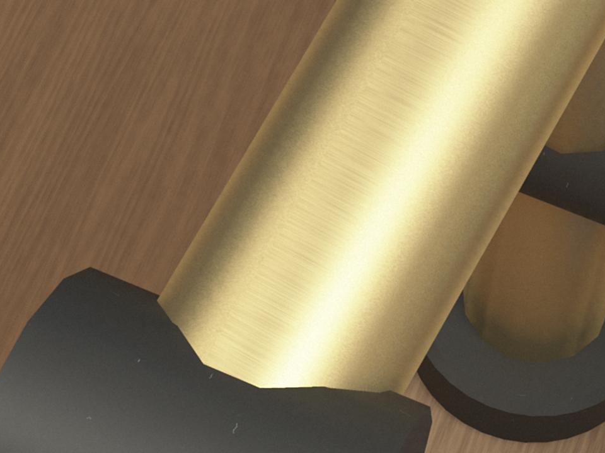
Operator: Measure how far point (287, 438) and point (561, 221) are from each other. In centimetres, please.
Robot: Approximately 32.4 cm
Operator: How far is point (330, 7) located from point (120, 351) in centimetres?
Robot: Approximately 159.6 cm
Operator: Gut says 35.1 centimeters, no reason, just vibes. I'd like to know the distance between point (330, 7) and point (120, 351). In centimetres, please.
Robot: Approximately 159.6 cm
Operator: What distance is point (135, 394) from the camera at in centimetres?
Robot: Approximately 45.6 cm
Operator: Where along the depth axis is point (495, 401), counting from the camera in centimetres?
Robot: Approximately 85.8 cm
